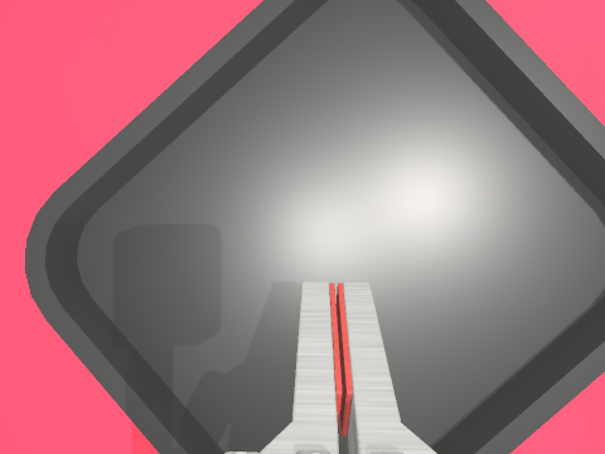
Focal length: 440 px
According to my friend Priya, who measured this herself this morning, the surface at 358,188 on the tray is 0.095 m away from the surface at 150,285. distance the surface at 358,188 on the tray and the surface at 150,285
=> 0.095 m
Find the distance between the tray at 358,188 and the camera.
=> 0.182 m
